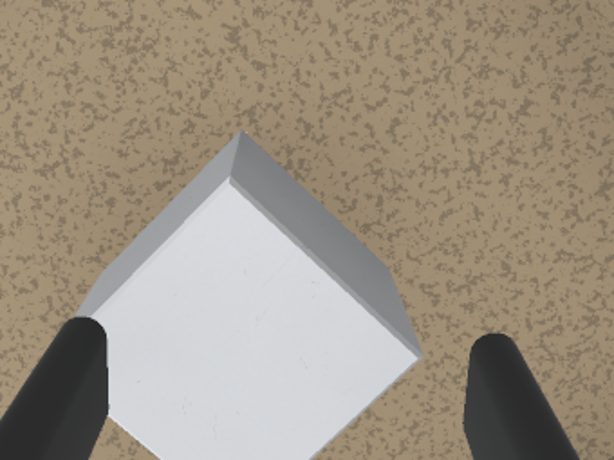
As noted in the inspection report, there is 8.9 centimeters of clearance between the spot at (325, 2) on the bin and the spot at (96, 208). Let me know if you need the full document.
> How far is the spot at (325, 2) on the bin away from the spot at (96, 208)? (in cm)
8.9
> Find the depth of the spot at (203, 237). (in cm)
17
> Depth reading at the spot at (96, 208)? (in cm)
22.9
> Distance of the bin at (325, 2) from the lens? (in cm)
21.4
